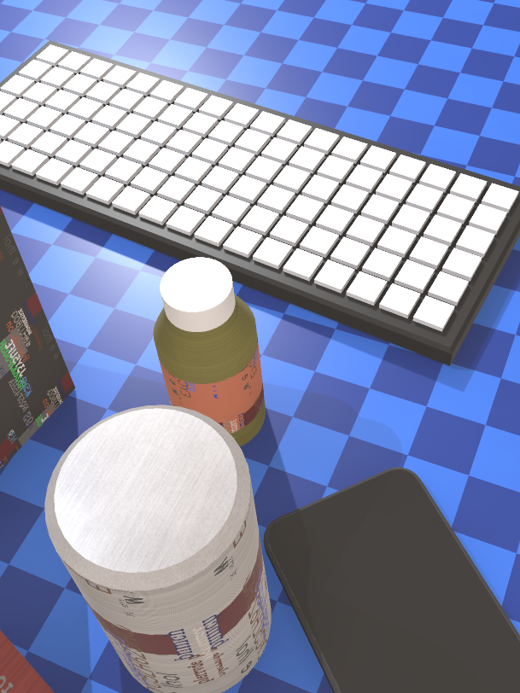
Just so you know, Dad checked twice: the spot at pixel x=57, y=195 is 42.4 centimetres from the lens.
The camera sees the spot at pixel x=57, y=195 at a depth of 42.4 centimetres.
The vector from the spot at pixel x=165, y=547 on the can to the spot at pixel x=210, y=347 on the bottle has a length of 9.6 centimetres.
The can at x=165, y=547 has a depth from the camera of 21.5 centimetres.
